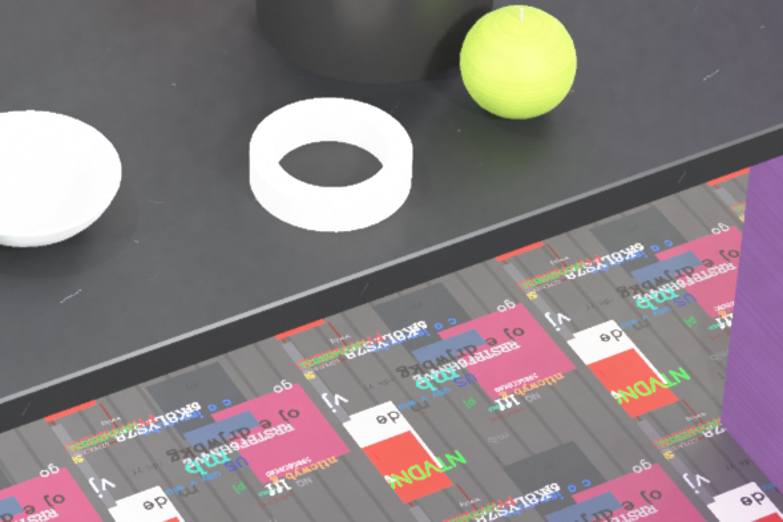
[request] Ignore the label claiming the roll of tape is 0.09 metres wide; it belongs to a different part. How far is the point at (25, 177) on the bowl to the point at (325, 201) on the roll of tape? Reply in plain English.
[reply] 0.2 metres or so.
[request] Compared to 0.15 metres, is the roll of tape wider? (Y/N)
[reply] N
